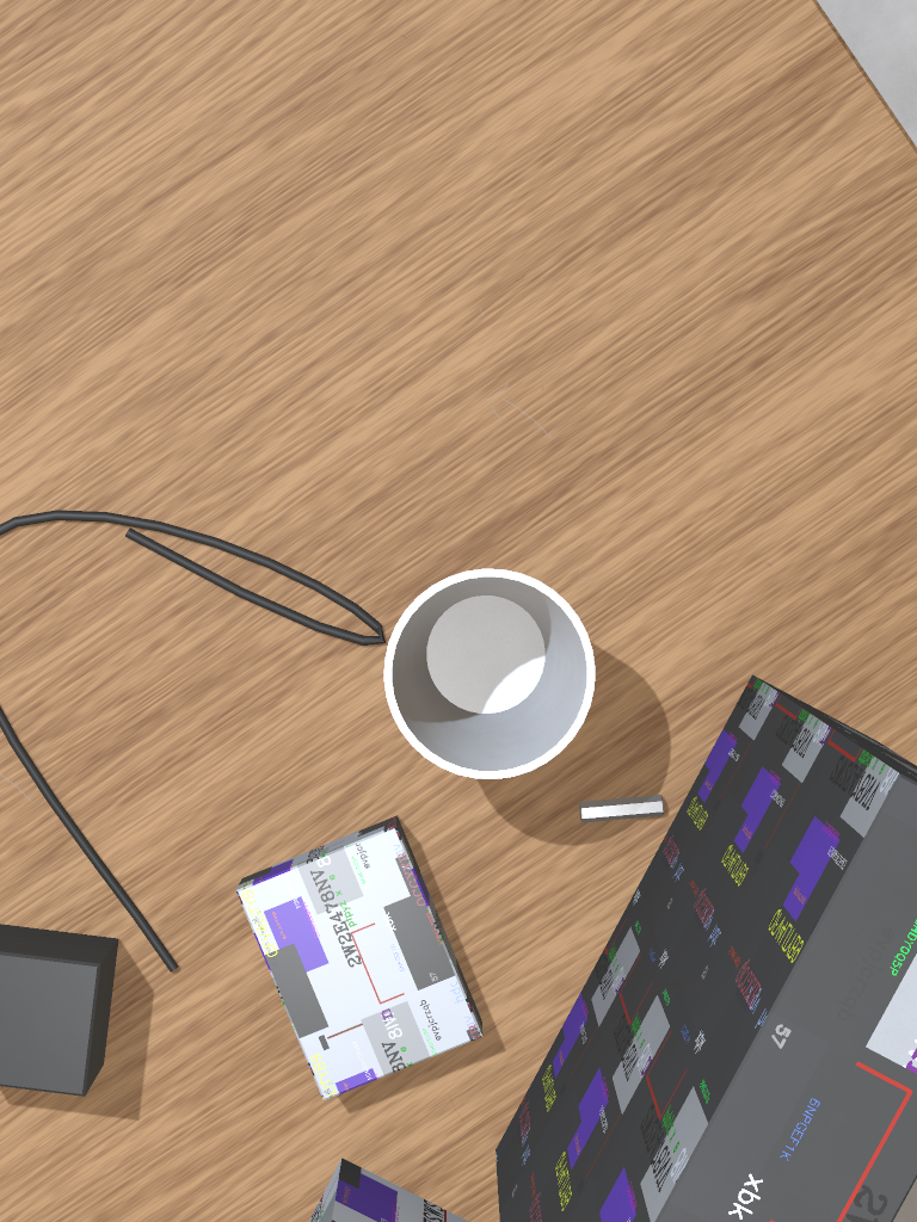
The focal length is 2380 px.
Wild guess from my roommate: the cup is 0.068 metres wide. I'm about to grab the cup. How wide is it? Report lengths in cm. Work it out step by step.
Depth ≈ 86.1 cm
Opposite edges: (415, 747), (563, 599)
Size in the image = √((563 − 415)² + (747 − 599)²) = 209 px
Physical size = depth × size in the image ÷ focal length = 86.1 × 209 ÷ 2380 = 7.6 cm
